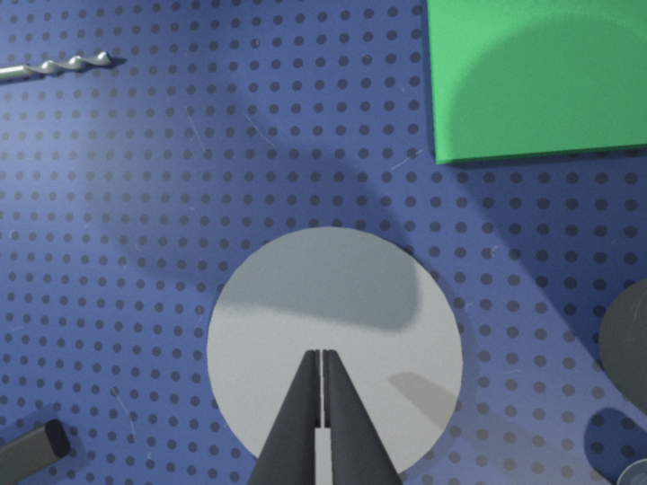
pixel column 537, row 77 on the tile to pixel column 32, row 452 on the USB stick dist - 25.9 cm.
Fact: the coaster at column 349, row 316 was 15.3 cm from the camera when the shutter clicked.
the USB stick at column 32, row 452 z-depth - 17 cm.
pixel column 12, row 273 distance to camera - 18.6 cm.
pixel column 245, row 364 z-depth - 16 cm.
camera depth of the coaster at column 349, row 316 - 15.3 cm.
